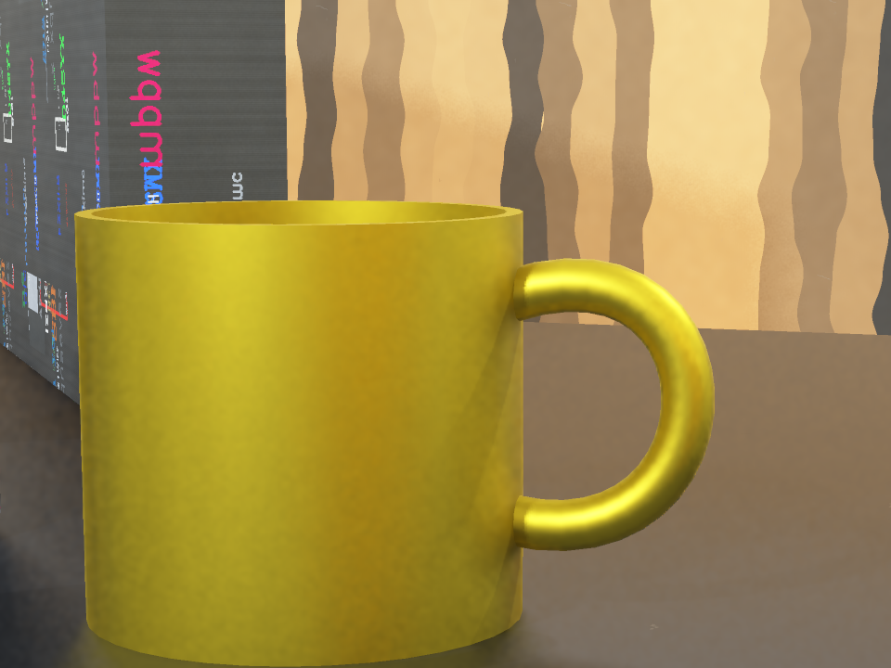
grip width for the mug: 4.6in
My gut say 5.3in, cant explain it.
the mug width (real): 4.6in
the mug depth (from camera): 14.9in
